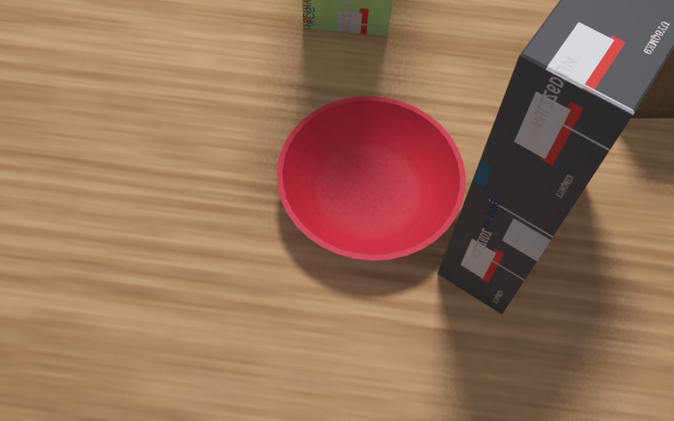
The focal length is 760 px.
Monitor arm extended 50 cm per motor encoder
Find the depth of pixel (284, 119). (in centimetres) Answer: 43.5 cm.
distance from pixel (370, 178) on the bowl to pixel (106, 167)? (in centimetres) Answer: 14.6 cm.
